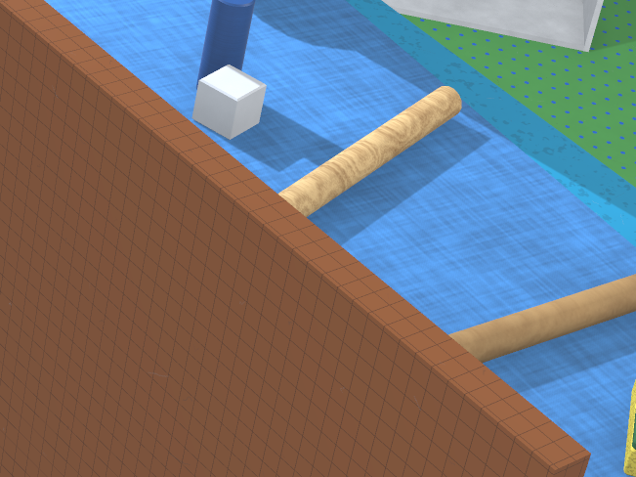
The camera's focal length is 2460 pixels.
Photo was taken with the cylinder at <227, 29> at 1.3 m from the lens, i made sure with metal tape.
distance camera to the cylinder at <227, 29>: 1.3 m
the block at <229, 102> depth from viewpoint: 1.29 m
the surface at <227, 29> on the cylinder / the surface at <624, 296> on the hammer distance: 0.26 m
